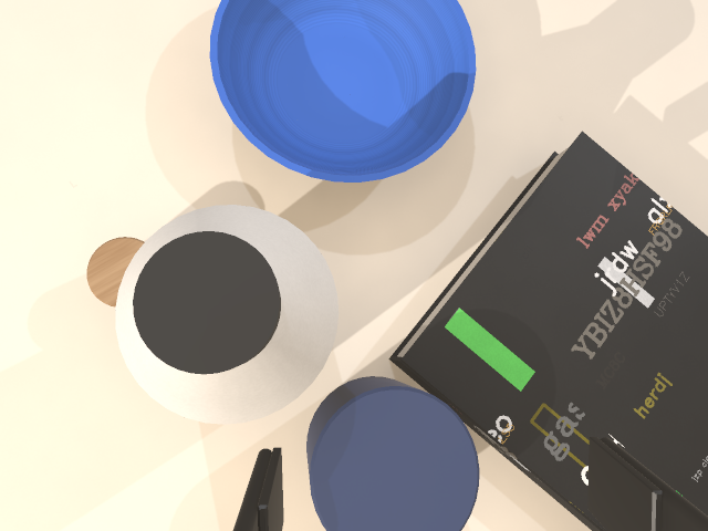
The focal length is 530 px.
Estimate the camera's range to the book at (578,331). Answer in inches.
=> 8.8
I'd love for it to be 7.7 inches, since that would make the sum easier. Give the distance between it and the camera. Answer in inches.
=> 8.8
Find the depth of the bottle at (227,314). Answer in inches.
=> 4.4
